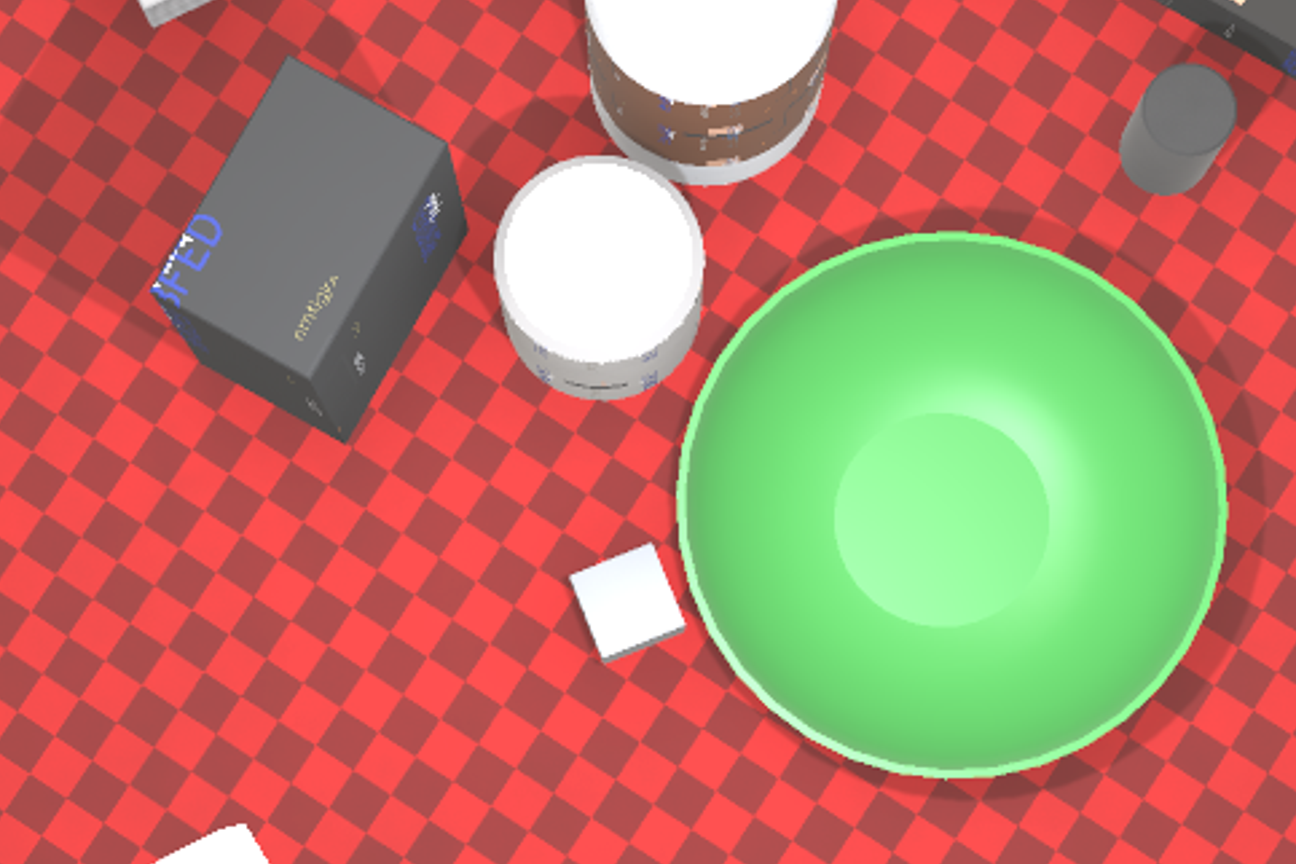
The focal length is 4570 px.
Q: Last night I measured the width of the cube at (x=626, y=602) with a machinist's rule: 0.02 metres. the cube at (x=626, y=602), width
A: 0.02 metres
